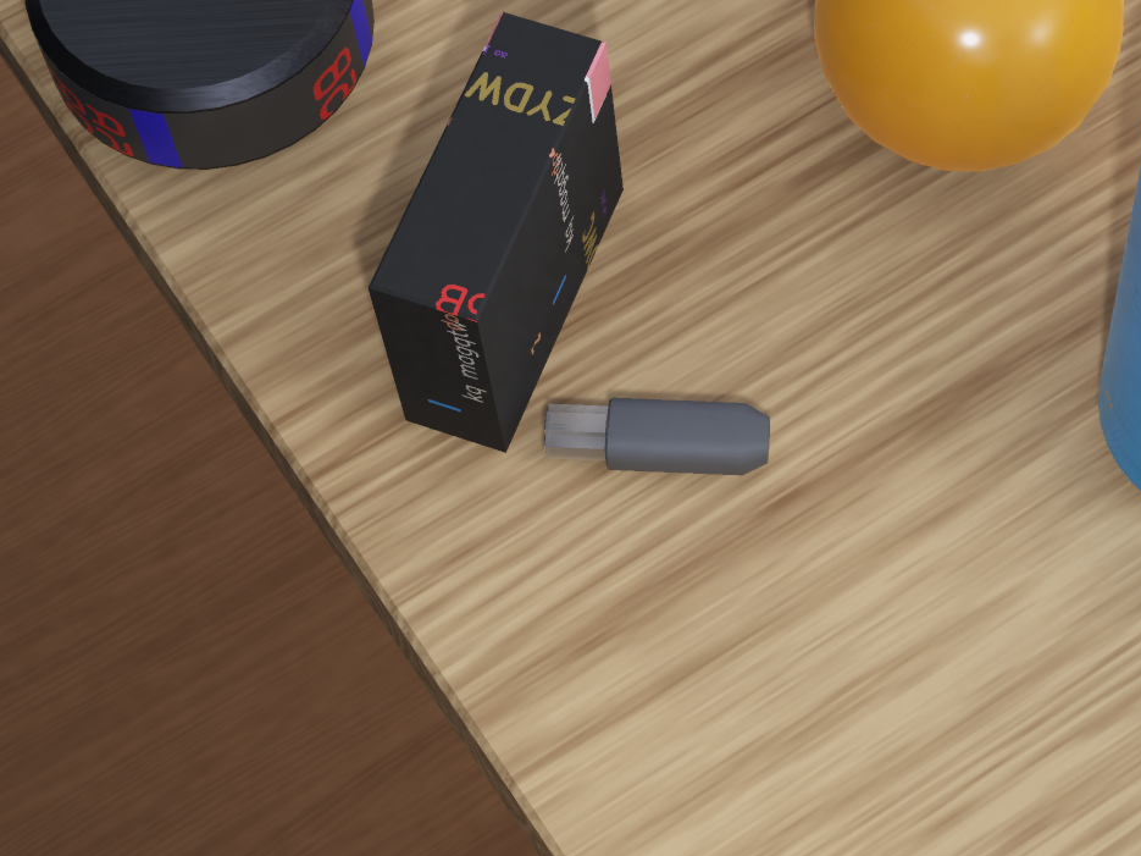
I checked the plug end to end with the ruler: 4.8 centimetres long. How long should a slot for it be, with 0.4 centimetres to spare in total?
5.2 centimetres
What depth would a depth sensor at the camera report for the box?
Approximately 57.8 centimetres
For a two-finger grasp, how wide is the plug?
Approximately 1.5 centimetres
